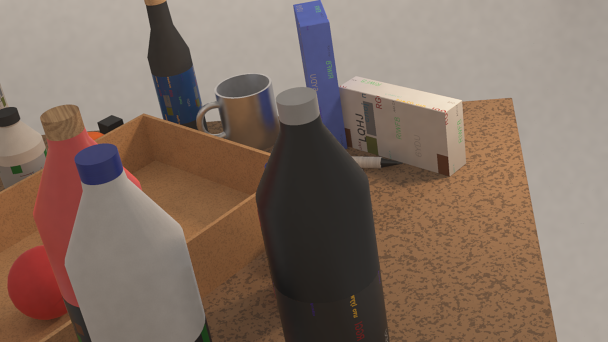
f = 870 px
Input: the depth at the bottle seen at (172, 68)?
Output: Roughly 47.6 inches.
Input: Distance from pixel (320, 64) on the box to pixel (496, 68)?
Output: Roughly 77.1 inches.
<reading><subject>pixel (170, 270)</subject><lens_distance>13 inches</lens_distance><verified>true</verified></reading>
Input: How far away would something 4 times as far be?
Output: 52 inches.
